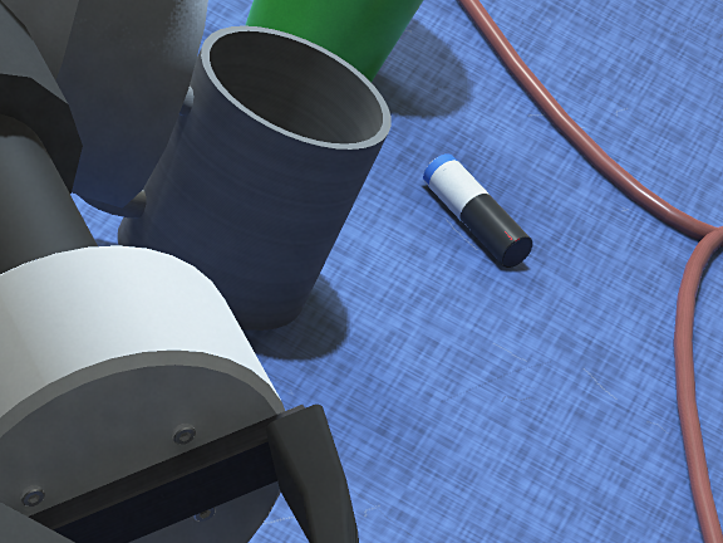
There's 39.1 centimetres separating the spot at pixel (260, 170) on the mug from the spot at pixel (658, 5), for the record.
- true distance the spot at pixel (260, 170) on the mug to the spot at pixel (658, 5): 39.1 centimetres
